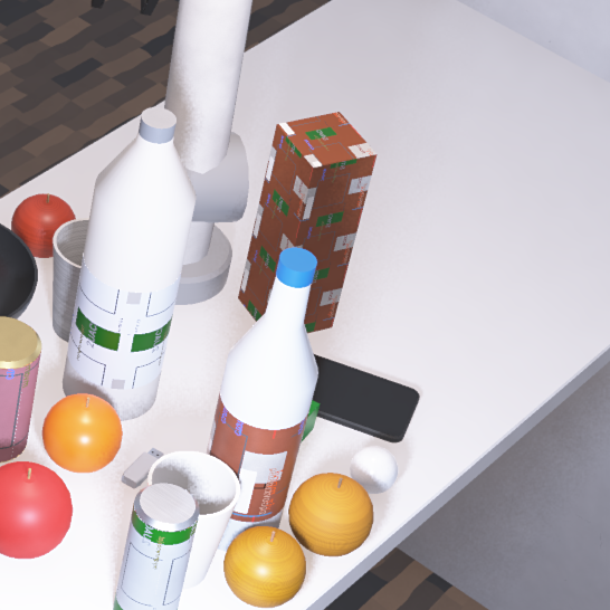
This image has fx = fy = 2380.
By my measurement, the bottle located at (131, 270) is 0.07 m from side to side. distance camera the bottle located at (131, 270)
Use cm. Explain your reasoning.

Actual span = 7.0 cm (as stated)
Edge pixels: (84, 252), (179, 272)
Apparent span = sqrt((179 - 84)^2 + (272 - 252)^2) = 97 px
Depth = focal length * actual span / apparent span = 2380 * 7.0 / 97 = 171.8 cm
